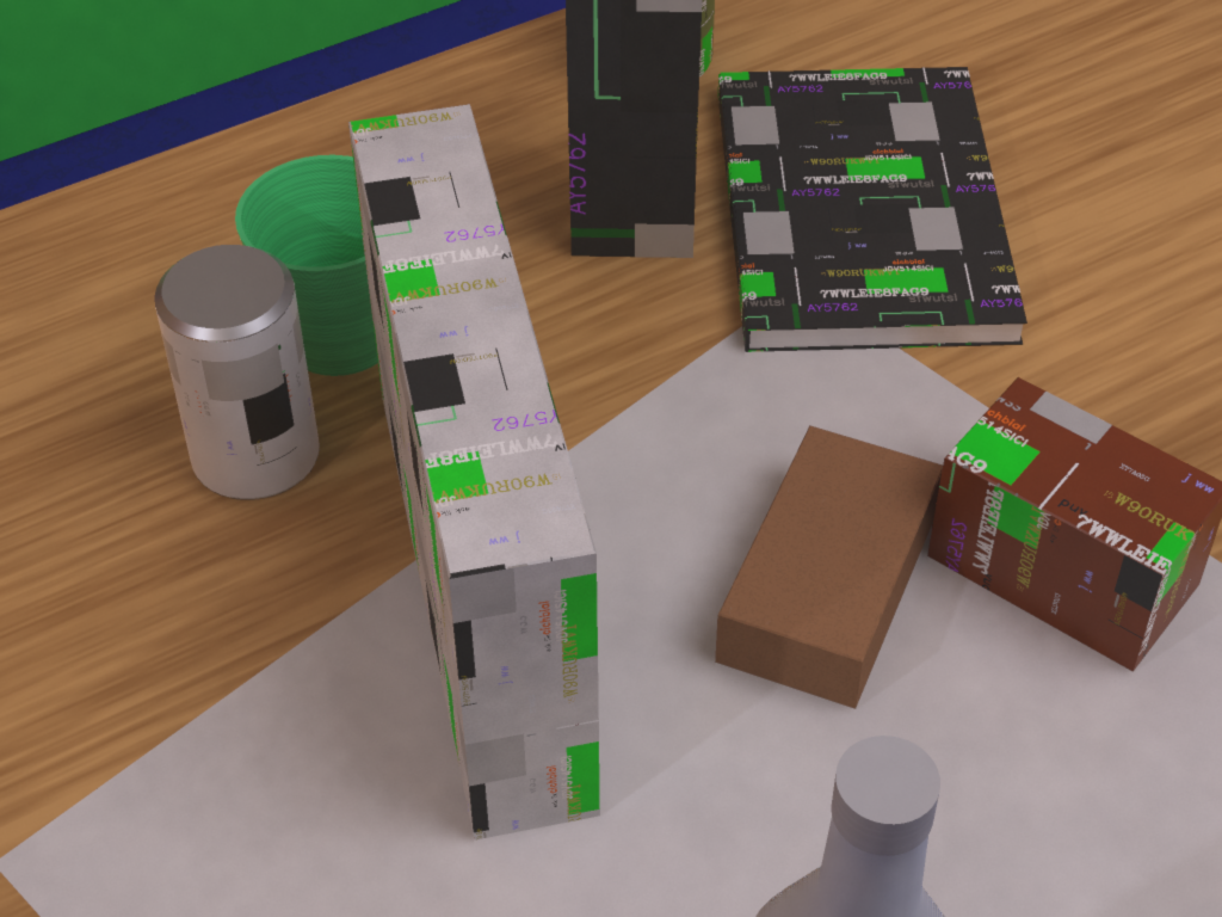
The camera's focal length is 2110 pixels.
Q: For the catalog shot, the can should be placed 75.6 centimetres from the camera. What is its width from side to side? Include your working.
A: Distance ≈ 102.2 cm
Endpoints: (173, 382), (305, 361)
Apparent span = √((305 - 173)² + (382 - 361)²) = 134 px
Physical span = distance × apparent span / focal length = 102.2 × 134 / 2110 = 6.5 cm
